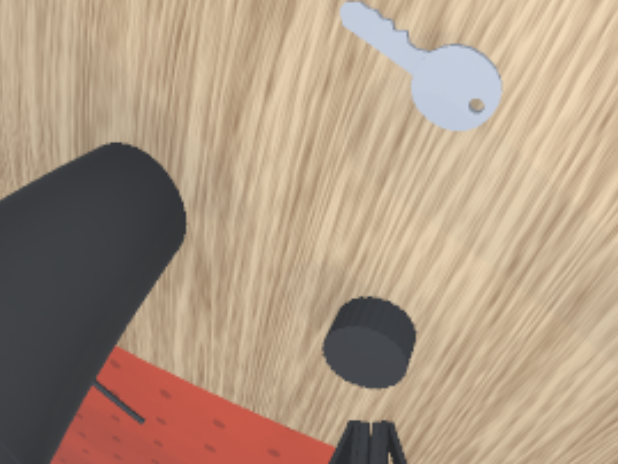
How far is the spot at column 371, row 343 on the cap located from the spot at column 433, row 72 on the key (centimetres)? 8.5
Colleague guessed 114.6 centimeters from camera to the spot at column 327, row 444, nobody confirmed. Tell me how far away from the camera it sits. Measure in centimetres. 22.4
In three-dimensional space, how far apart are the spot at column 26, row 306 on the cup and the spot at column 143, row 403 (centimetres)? 18.1
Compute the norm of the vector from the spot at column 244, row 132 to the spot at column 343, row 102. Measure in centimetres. 3.3
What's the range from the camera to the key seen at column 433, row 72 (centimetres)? 11.6
